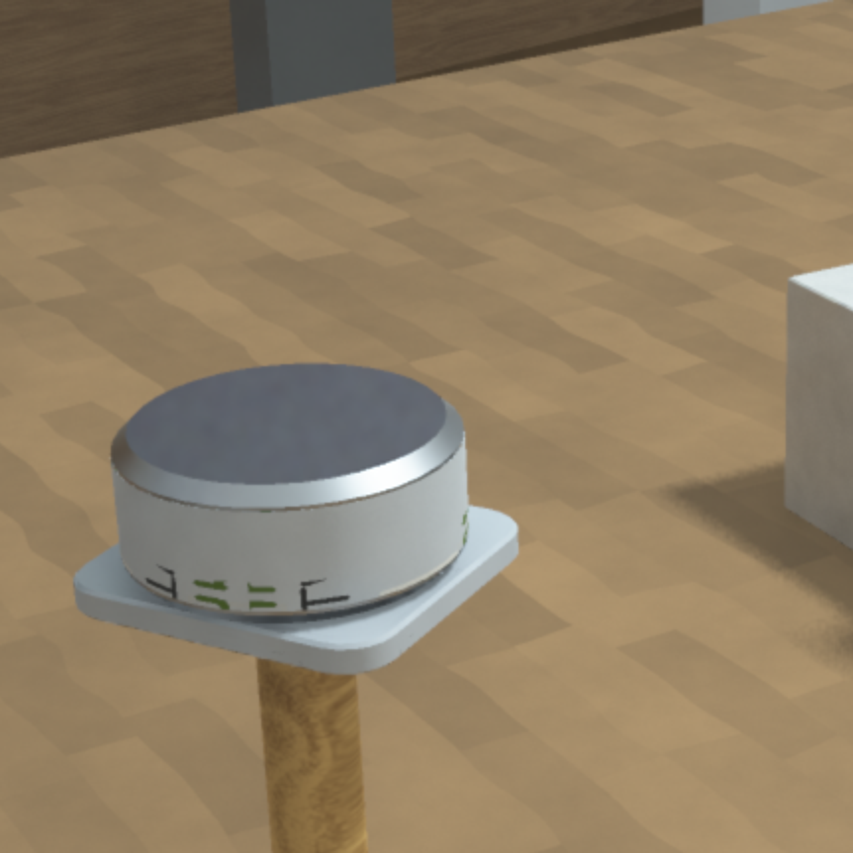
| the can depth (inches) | 21.8 |
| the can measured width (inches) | 3.3 |
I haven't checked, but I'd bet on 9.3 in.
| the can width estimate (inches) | 3.3 |
